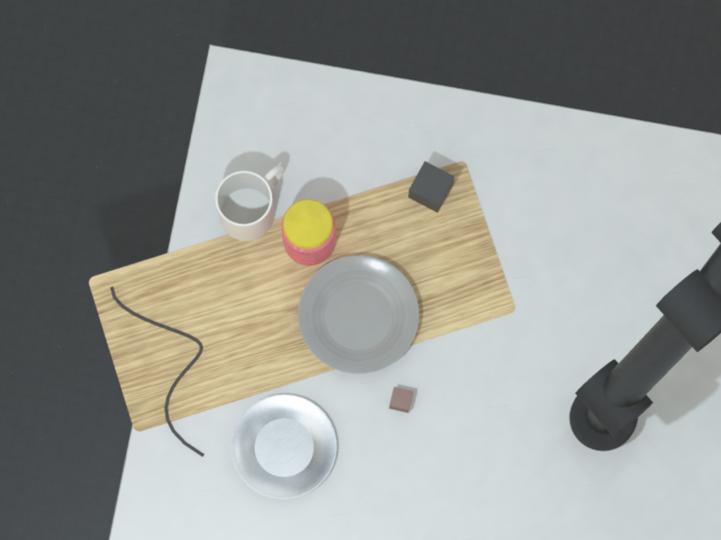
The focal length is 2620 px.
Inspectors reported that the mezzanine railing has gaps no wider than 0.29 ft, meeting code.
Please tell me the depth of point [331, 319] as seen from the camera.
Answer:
approx. 12.4 ft
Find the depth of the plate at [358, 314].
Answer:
approx. 12.4 ft
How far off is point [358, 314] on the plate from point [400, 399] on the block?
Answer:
approx. 0.5 ft
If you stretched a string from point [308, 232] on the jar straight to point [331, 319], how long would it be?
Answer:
approx. 0.5 ft
